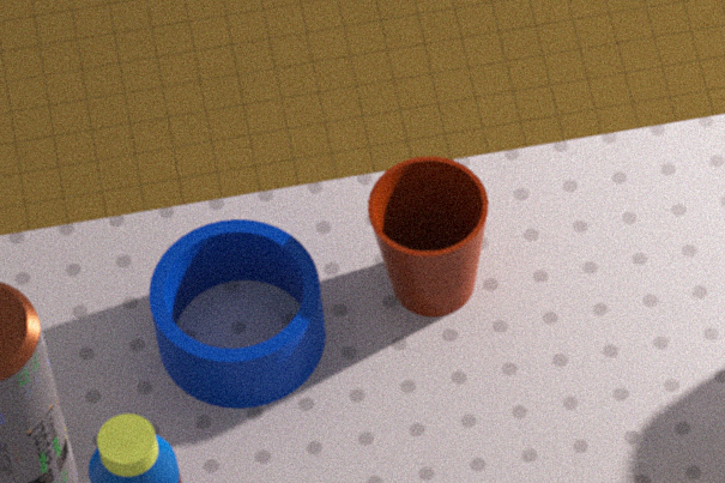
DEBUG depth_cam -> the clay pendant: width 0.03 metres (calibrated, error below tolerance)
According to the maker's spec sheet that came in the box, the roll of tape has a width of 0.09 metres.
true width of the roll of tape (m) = 0.09
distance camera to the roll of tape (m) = 1.99
